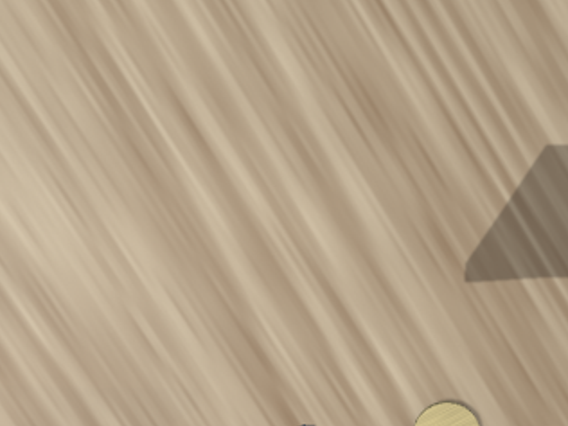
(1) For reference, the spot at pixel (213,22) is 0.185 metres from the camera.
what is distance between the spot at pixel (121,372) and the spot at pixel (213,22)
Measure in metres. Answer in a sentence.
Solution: The distance from the spot at pixel (121,372) to the spot at pixel (213,22) is 0.103 metres.
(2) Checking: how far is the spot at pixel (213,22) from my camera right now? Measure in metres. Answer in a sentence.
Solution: The range from the camera to the spot at pixel (213,22) is 0.185 metres.
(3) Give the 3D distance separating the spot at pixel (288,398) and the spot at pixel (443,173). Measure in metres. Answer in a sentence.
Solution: As the crow flies, the spot at pixel (288,398) to the spot at pixel (443,173) is 0.078 metres.
